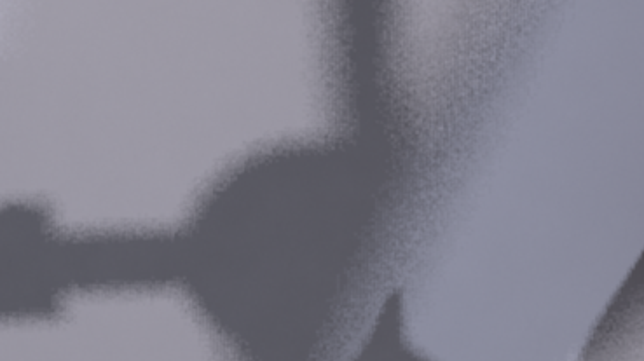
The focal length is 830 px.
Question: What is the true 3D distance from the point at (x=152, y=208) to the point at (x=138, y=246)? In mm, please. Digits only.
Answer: 11

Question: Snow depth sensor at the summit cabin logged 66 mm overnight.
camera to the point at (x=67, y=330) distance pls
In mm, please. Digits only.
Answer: 200

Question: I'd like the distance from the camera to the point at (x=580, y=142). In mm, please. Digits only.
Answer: 199

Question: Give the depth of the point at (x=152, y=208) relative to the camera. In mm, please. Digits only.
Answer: 189

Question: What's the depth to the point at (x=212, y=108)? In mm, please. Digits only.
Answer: 181

